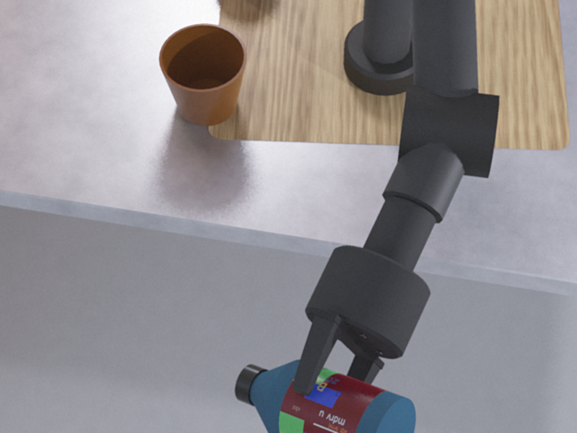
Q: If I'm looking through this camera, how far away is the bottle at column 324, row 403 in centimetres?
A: 95.8 centimeters
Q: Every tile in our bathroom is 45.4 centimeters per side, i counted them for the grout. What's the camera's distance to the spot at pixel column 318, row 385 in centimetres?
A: 96.9 centimeters
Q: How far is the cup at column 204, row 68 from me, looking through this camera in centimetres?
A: 141.1 centimeters
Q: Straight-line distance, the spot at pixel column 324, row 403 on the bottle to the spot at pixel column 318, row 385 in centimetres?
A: 1.7 centimeters
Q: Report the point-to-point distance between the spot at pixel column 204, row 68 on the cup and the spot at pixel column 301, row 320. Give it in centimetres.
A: 77 centimeters
